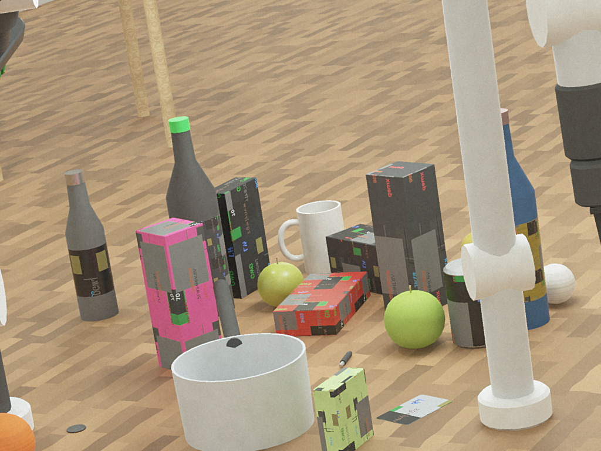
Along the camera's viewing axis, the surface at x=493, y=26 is 4.89 m out.
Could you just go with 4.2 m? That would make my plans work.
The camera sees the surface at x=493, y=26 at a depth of 4.89 m.
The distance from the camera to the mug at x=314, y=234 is 3.01 m.
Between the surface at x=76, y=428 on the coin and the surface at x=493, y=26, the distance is 2.61 m.
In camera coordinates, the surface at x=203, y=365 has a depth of 2.48 m.
